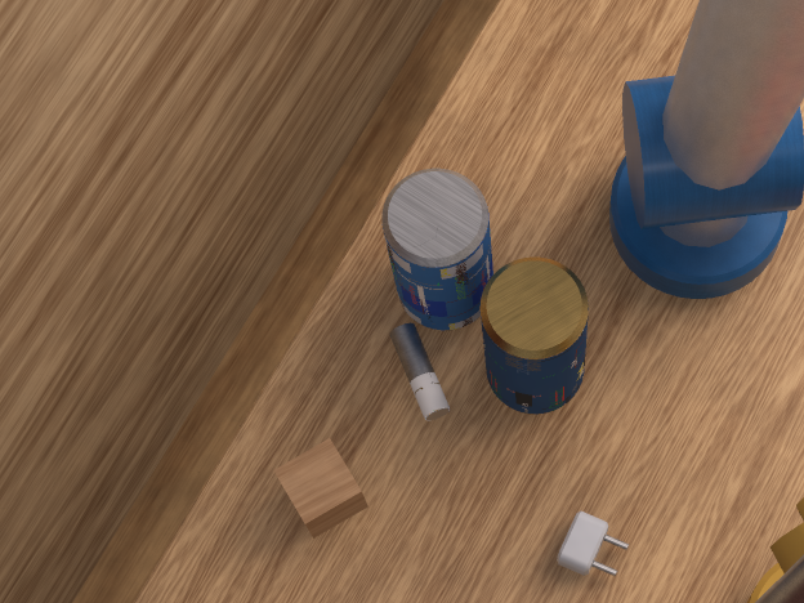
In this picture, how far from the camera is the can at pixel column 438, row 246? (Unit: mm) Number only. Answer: 1033
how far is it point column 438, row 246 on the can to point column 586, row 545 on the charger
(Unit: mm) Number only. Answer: 214
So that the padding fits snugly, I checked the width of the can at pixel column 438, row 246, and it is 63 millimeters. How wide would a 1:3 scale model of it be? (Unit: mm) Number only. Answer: 21
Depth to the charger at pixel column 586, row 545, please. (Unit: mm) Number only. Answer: 1088
